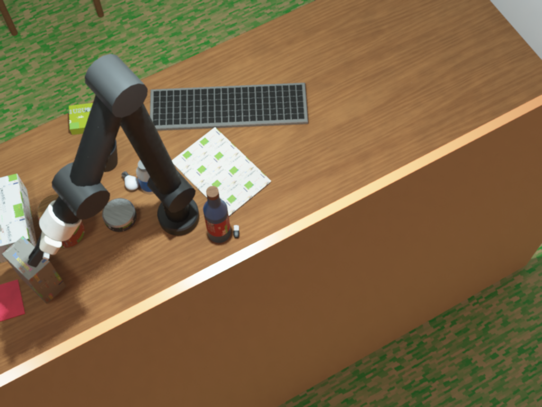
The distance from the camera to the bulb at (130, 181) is 2.14 m.
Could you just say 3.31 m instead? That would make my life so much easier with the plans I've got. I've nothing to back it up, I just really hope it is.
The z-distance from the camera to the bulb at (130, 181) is 2.14 m.
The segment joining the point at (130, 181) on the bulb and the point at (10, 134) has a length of 1.4 m.
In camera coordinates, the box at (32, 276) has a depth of 1.89 m.
